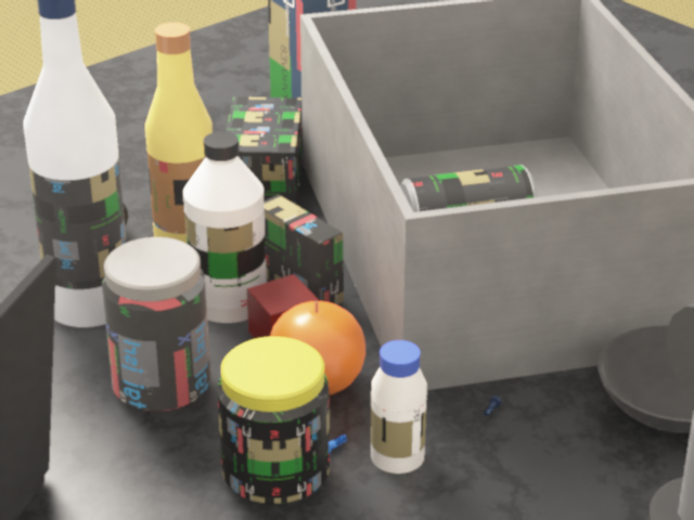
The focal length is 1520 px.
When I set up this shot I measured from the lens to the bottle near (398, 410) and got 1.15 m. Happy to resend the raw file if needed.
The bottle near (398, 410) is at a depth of 1.15 m.
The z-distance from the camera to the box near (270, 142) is 1.51 m.
